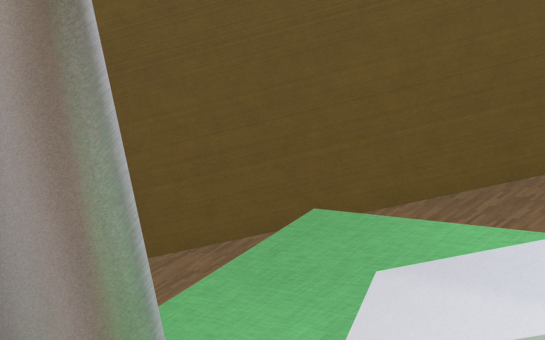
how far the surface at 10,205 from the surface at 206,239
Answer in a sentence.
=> I get 360.3 centimetres.
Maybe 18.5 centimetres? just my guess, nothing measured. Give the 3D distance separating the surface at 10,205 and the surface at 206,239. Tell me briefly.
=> ~360.3 centimetres
